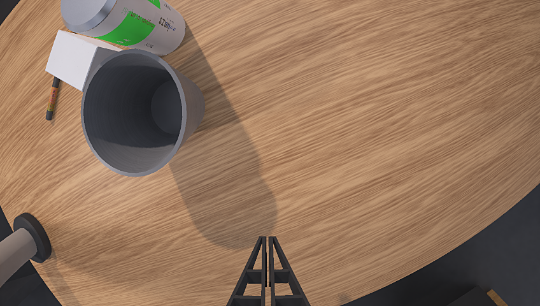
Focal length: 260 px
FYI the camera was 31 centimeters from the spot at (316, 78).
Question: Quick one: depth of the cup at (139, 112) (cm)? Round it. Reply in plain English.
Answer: That's 29 centimeters.

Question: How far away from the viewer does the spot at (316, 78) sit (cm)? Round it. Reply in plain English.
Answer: Using the given value, 31 centimeters.

